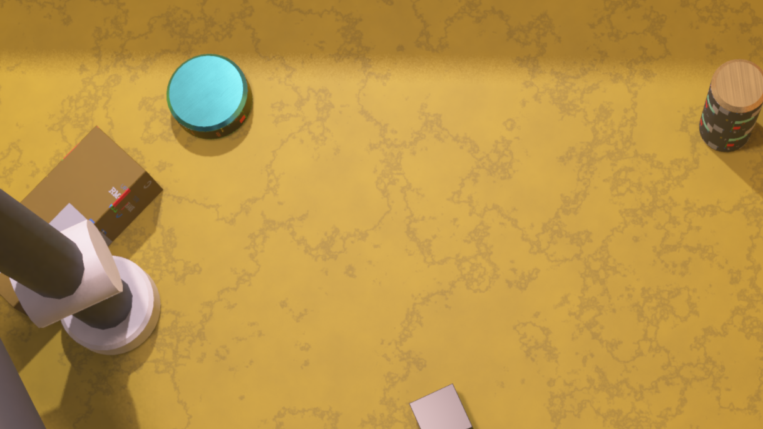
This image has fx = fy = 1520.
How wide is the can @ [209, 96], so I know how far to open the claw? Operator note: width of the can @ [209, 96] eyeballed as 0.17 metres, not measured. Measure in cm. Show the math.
Distance from the camera: about 156.5 cm
Endpoints: (175, 119), (243, 74)
Apparent size = sqrt((243 - 175)^2 + (119 - 74)^2) = 82 px
Actual size = distance from the camera * apparent size / focal length = 156.5 * 82 / 1520 = 8.4 cm
